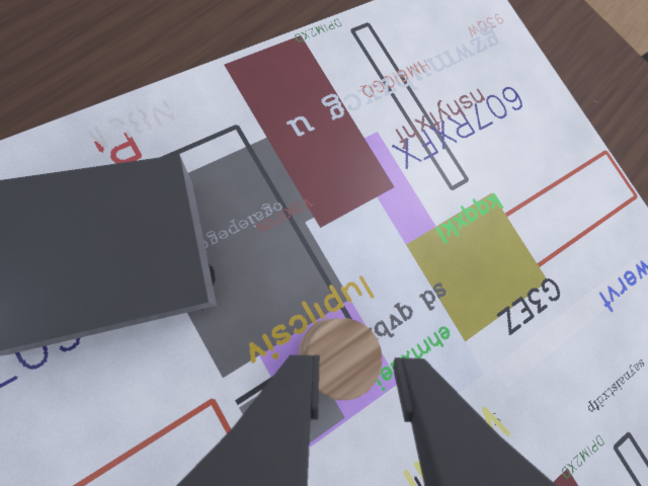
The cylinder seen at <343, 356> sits 0.15 metres from the camera.
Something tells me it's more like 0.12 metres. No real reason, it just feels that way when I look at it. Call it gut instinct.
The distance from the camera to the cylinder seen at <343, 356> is 0.15 metres.
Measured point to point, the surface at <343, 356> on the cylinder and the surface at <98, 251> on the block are 0.1 metres apart.
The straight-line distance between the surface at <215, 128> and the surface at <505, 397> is 0.2 metres.
